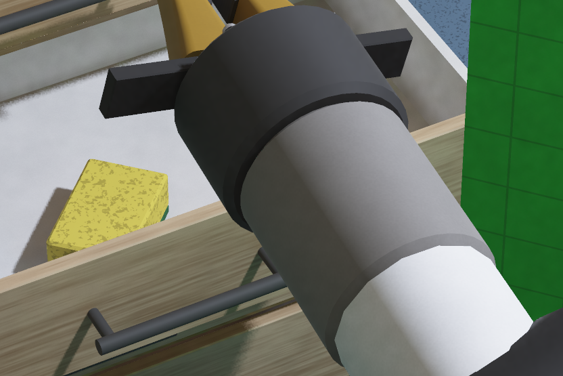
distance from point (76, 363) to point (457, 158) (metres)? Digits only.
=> 0.289
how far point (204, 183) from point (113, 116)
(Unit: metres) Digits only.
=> 1.186
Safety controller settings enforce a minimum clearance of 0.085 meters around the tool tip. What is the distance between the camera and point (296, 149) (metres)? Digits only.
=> 0.962
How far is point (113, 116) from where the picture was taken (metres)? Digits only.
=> 0.998
